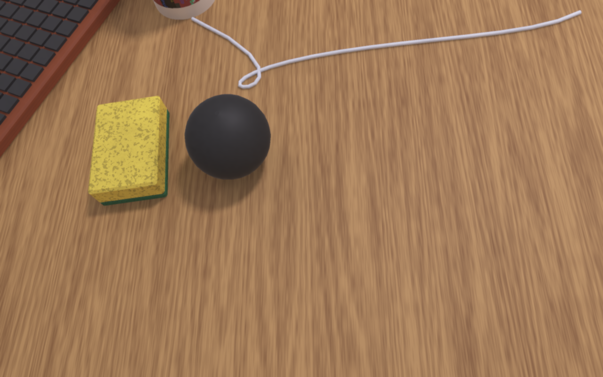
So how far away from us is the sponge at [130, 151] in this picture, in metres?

0.391 m.

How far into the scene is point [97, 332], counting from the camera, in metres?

0.357 m.

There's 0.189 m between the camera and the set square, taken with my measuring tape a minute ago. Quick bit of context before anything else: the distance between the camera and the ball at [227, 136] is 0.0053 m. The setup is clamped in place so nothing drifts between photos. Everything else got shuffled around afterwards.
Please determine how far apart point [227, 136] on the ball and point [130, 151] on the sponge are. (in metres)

0.098 m.

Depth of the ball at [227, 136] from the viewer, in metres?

0.0053 m can't be right. It looks like about 0.346 m.

